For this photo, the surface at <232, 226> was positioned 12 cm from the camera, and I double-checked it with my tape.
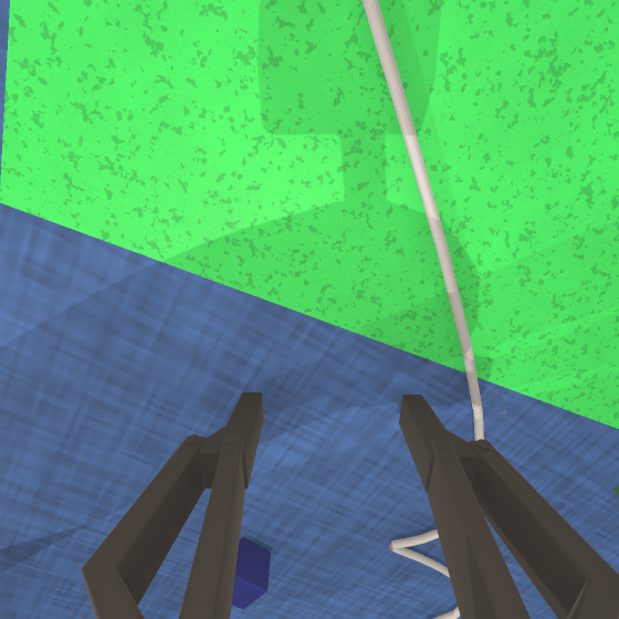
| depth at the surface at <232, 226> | 12 cm |
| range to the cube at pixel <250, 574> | 17.2 cm |
